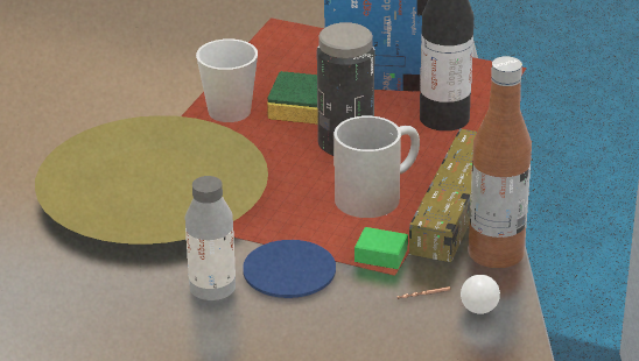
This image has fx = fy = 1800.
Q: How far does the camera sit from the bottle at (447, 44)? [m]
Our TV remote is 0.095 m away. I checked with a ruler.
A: about 2.05 m
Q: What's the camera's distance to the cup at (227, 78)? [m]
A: about 2.09 m
